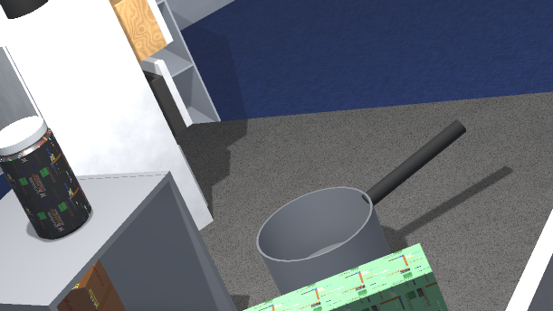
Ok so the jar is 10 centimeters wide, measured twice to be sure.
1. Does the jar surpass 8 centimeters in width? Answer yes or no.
Yes
